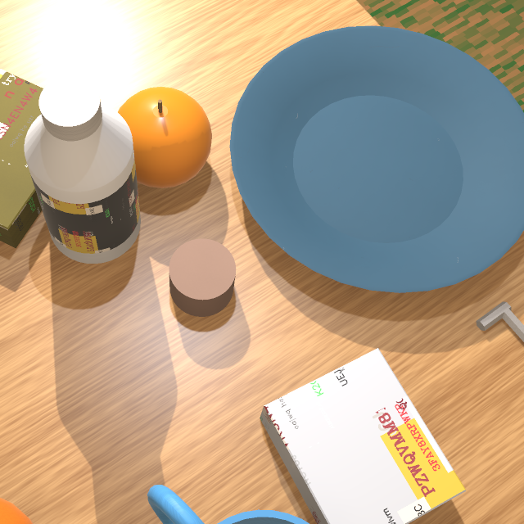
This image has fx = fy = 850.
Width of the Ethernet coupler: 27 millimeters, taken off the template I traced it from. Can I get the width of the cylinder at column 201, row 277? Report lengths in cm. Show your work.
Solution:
Distance from the camera ≈ 49.3 cm
Endpoints: (169, 277), (234, 277)
Span in the image = 234 − 169 = 65 px
Physical span = distance from the camera × span in the image / focal length = 49.3 × 65 / 850 = 3.8 cm
